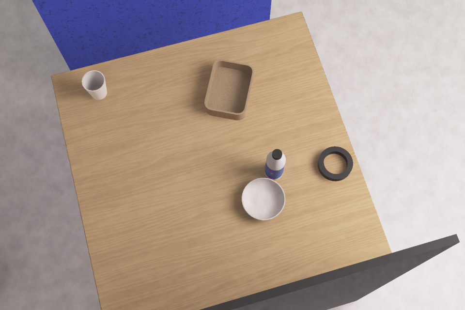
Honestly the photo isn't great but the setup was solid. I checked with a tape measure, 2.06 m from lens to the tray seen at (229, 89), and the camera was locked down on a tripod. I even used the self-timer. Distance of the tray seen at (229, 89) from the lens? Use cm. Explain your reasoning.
Distance from the camera = 206.0 cm (given)
No estimate is needed, so the answer is 206.0 cm.
